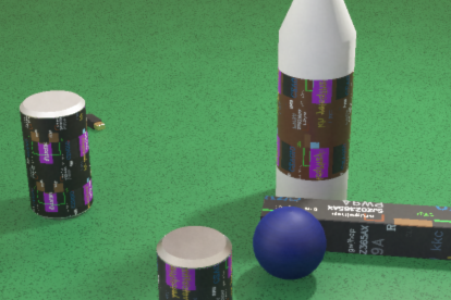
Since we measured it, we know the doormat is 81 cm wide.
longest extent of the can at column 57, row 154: 13.1 cm
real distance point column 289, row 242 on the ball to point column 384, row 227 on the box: 11.2 cm
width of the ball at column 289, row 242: 6.4 cm
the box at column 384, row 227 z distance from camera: 82.6 cm
